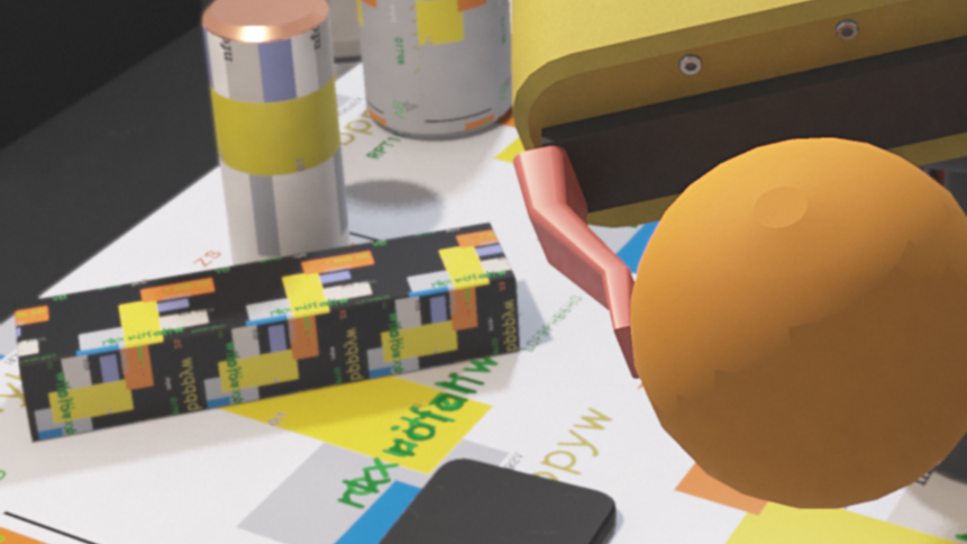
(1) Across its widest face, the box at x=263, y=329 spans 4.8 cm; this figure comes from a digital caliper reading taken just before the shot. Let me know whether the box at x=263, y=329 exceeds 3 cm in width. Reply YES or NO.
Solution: YES
